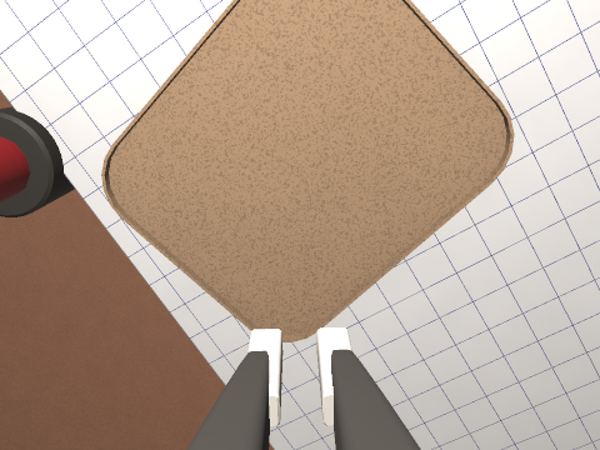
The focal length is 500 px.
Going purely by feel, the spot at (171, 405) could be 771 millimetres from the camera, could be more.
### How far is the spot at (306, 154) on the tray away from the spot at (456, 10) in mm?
153 millimetres

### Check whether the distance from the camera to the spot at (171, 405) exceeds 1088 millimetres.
Yes

